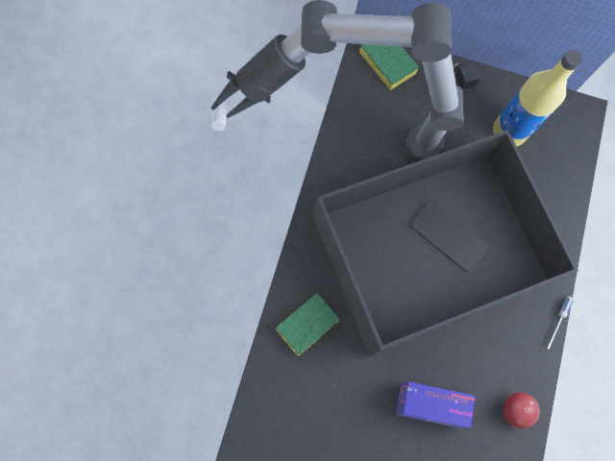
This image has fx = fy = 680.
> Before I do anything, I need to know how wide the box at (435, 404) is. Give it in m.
I'd put it at 0.06 m.
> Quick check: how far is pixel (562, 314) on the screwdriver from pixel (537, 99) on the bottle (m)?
Estimated: 0.42 m.
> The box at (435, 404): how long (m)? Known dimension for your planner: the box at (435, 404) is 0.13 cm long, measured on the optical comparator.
0.13 cm can't be right. It looks like about 0.13 m.
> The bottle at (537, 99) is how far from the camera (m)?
The bottle at (537, 99) sits about 1.25 m away.
